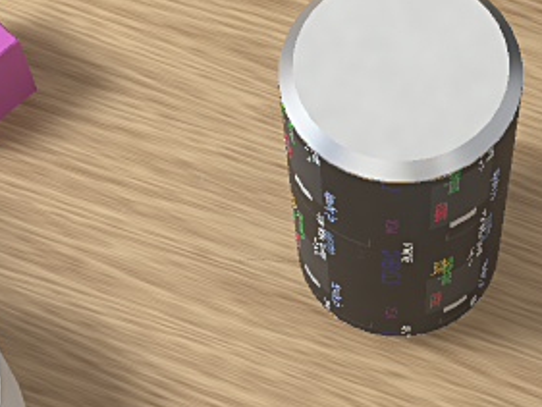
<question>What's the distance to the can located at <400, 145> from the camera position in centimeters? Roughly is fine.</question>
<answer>Somewhere near 47 cm.</answer>
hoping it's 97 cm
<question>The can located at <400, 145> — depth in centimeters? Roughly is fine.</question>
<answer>About 47 cm from the camera.</answer>
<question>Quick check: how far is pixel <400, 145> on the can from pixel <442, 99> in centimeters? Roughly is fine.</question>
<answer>Approximately 2 cm.</answer>
